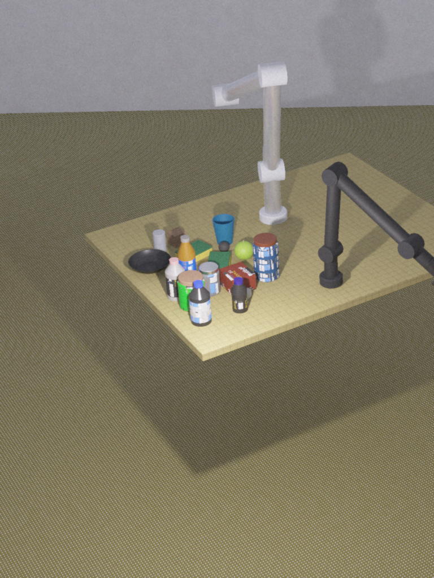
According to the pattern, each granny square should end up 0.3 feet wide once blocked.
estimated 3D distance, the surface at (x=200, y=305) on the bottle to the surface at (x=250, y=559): 3.2 feet
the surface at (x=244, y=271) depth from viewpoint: 13.8 feet
